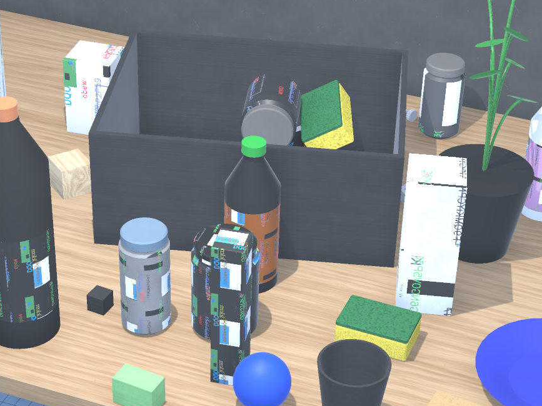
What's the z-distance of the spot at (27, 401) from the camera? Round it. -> 290 cm
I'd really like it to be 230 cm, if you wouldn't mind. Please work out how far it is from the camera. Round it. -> 290 cm
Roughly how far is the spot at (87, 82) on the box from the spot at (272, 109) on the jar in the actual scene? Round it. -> 32 cm
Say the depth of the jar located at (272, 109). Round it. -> 183 cm
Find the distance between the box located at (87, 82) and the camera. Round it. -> 200 cm
